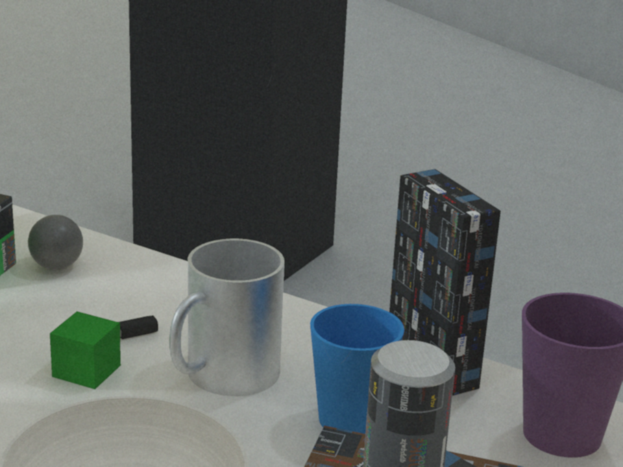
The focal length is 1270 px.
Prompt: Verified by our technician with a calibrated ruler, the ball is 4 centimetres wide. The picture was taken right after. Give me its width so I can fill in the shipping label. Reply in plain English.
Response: No need to estimate: it's 4 centimetres.

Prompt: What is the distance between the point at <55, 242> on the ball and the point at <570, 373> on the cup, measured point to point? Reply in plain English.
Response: Straight line: 38.9 centimetres.

